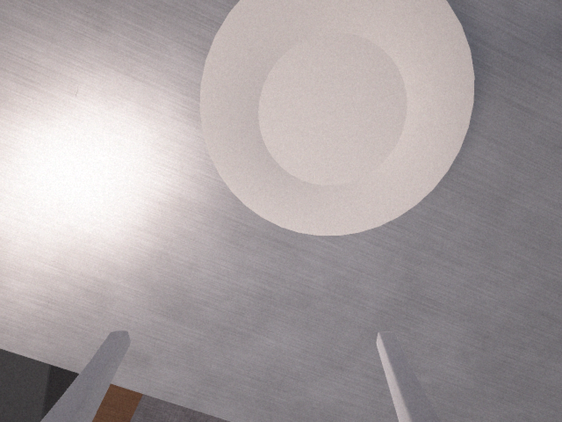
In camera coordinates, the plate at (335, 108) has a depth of 24.2 centimetres.
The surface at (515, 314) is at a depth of 31.6 centimetres.
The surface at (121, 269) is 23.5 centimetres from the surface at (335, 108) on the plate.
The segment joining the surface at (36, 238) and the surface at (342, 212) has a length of 27 centimetres.
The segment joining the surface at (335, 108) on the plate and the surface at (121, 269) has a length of 23.5 centimetres.
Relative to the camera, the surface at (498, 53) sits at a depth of 21.1 centimetres.
